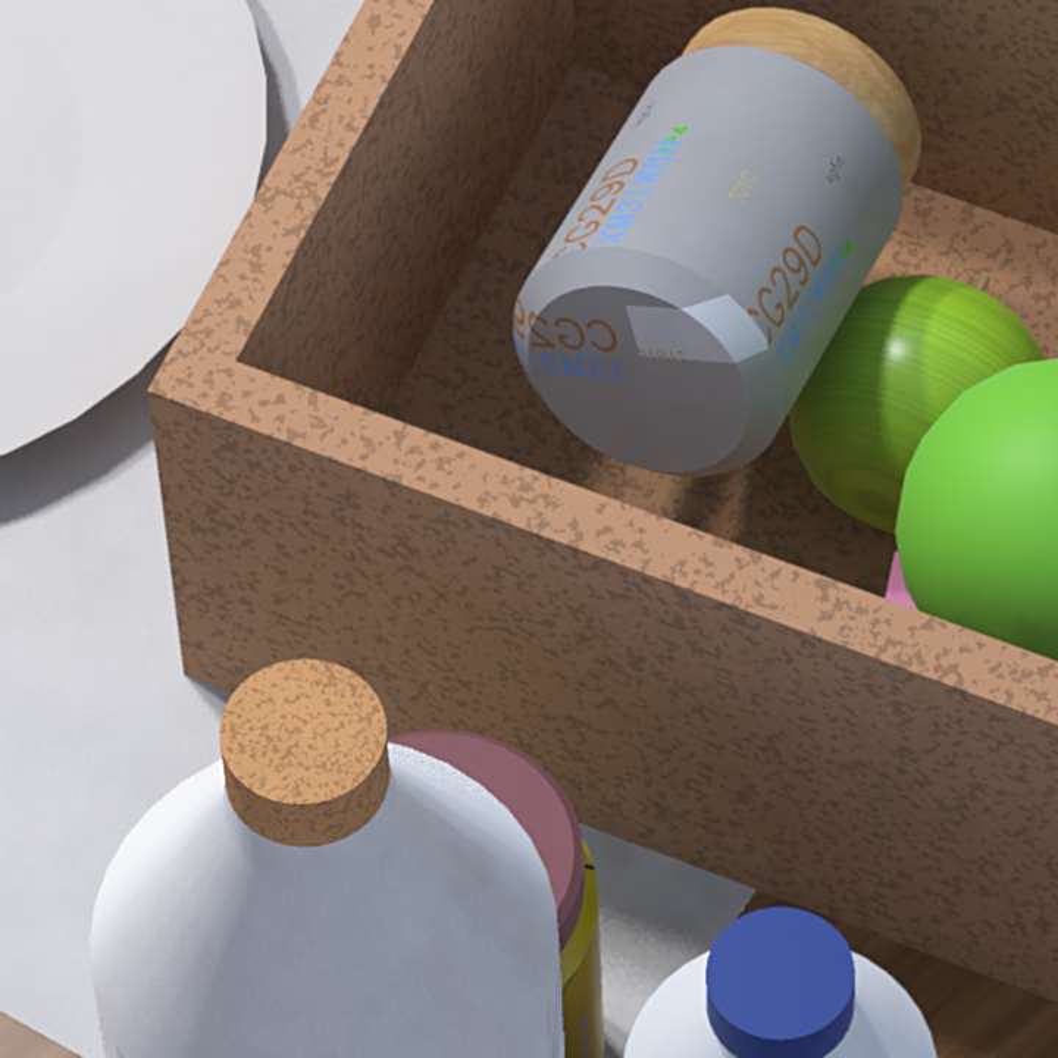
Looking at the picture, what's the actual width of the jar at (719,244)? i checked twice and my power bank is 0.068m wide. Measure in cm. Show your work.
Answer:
Depth ≈ 174.0 cm
Opposite edges: (598, 169), (845, 313)
Size in the image = √((845 - 598)² + (313 - 169)²) = 286 px
Focal length ≈ 7910 px
True size = depth × size in the image / focal length = 174.0 × 286 / 7910 = 6.3 cm
